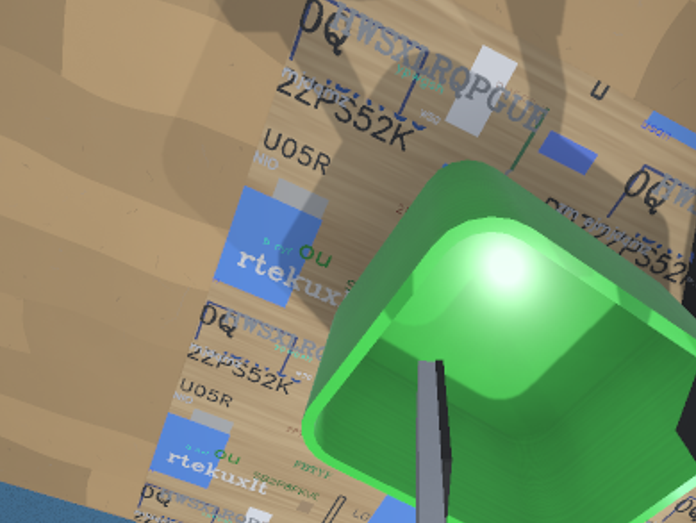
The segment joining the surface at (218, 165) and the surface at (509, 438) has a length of 8.4 in.
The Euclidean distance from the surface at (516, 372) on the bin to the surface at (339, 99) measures 6.5 in.
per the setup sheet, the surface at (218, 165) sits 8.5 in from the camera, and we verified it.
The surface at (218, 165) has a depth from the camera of 8.5 in.
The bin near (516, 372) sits 9.4 in from the camera.
